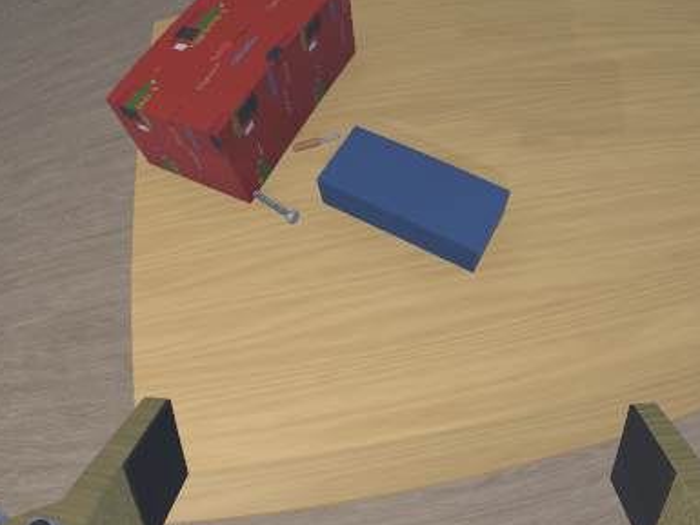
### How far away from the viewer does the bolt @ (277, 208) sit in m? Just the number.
0.428

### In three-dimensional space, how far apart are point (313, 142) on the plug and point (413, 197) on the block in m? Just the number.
0.117

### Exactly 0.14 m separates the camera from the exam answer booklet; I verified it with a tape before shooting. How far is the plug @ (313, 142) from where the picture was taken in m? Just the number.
0.454

